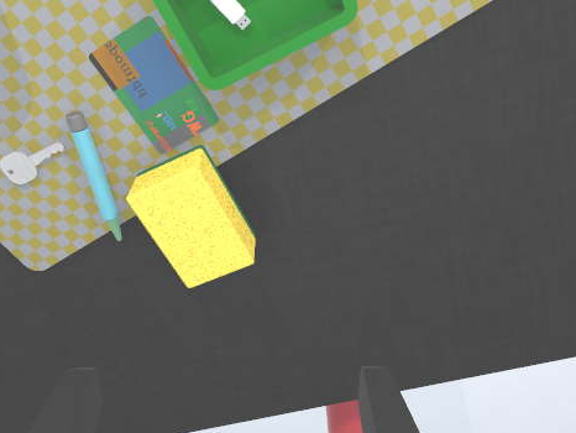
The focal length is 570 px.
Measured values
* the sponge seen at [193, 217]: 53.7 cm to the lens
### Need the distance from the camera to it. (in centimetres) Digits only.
53.7

